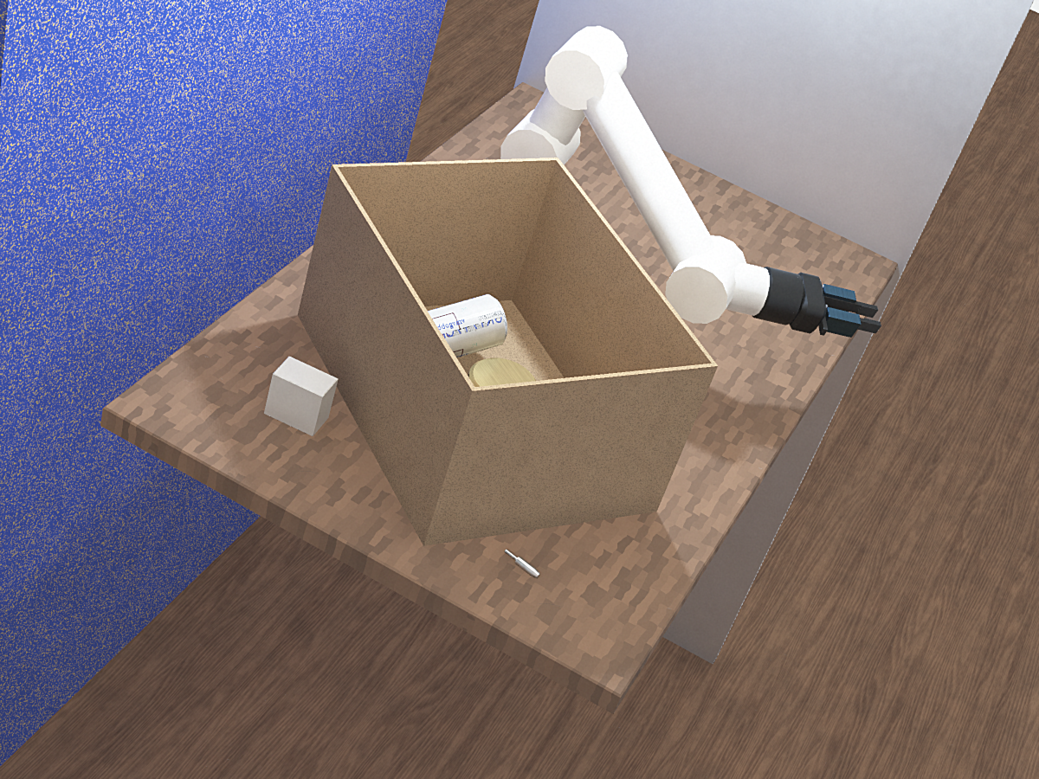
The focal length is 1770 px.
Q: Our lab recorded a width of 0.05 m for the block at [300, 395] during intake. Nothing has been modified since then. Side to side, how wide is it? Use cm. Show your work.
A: Physical size = 5.0 cm (as stated)
No estimate is needed, so the answer is 5.0 cm.
